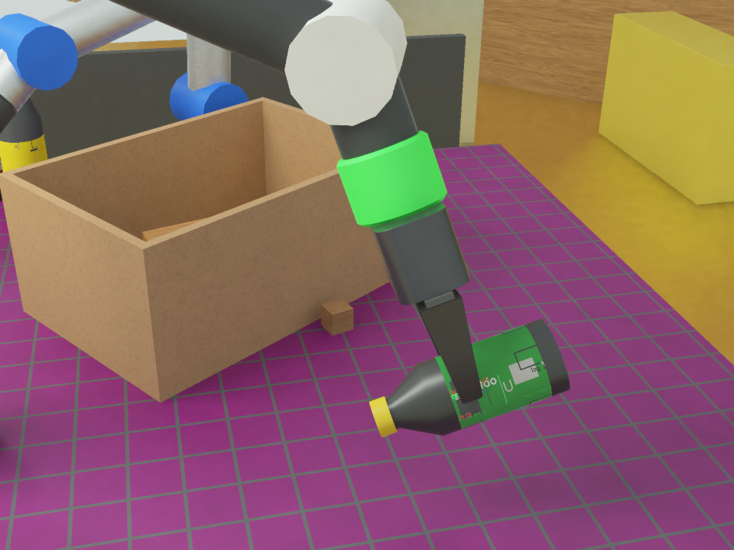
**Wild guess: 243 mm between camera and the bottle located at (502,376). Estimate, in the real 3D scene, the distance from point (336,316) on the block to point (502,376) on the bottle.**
345 mm.

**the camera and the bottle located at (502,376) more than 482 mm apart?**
Yes.

